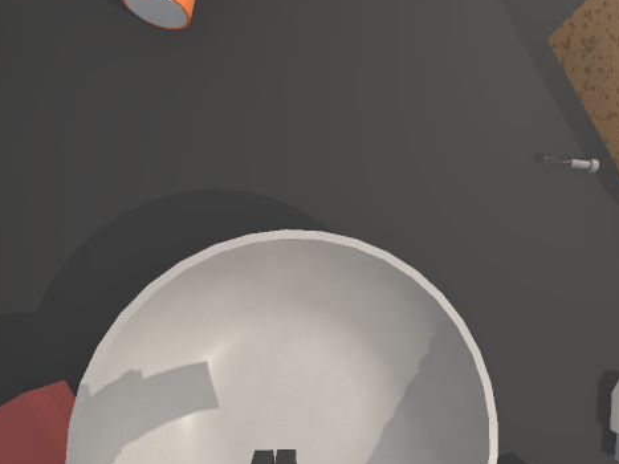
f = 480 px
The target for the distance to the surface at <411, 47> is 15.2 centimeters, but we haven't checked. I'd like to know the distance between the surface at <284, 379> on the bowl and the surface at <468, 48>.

17.2 centimeters

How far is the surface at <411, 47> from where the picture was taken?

22.4 centimeters

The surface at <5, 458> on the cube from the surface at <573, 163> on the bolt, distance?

24.6 centimeters

